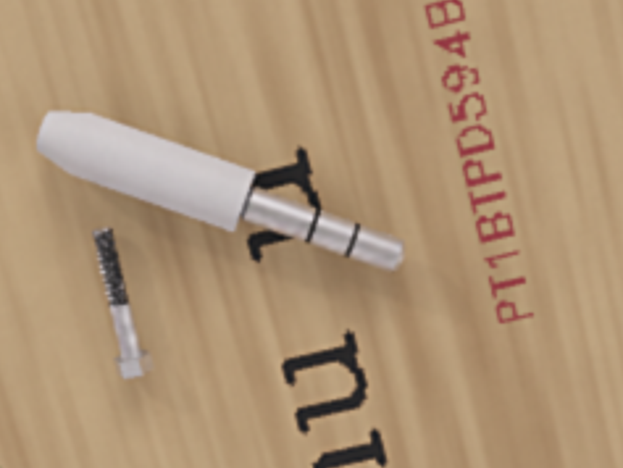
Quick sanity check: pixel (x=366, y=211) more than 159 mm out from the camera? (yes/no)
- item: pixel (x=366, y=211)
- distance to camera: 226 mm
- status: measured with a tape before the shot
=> Yes
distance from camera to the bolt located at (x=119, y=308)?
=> Approximately 226 mm
